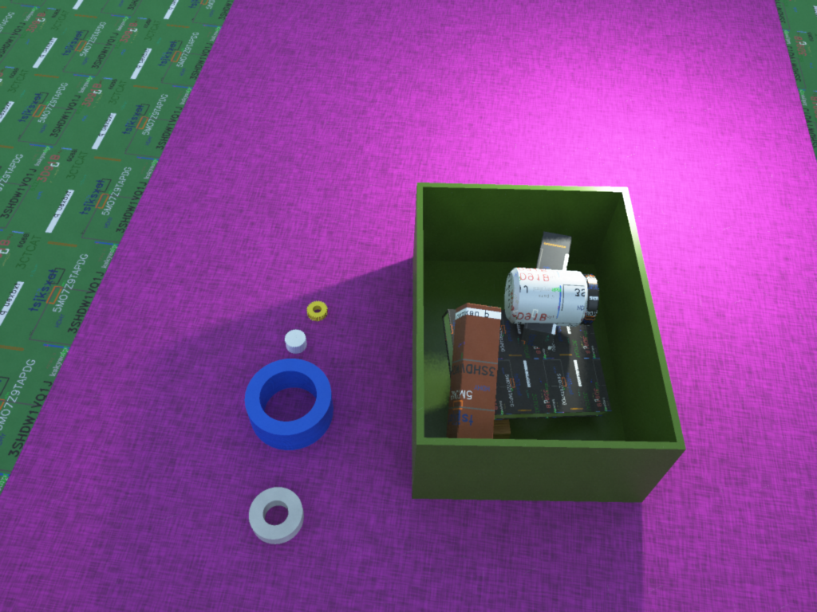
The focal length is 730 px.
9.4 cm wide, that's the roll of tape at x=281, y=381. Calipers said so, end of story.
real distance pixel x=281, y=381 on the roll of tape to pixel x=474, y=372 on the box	24.2 cm
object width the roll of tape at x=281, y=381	9.4 cm
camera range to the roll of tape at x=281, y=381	85.1 cm
